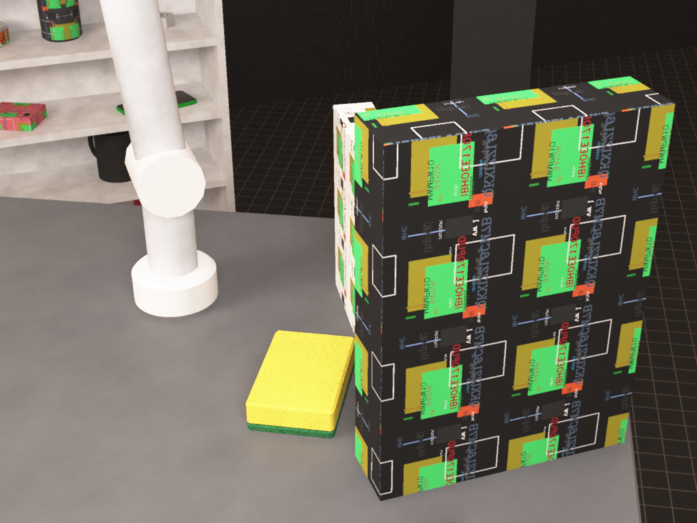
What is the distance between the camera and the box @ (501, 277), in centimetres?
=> 69.9 cm
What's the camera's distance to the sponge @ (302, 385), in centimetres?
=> 83.5 cm
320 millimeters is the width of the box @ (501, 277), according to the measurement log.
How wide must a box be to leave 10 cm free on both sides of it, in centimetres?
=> 52 cm
